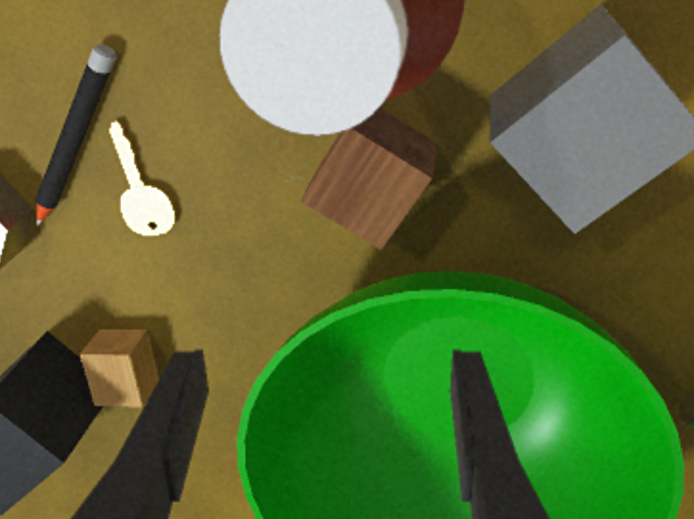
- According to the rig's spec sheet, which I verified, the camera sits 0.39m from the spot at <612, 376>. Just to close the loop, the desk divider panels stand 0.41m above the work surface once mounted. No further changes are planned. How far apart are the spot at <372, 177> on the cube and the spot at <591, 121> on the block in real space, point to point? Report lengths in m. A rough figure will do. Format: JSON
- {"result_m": 0.1}
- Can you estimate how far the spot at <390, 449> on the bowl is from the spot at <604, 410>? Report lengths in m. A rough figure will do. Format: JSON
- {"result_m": 0.13}
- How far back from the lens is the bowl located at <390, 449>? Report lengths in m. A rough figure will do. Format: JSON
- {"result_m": 0.47}
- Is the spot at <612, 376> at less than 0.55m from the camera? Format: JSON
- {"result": true}
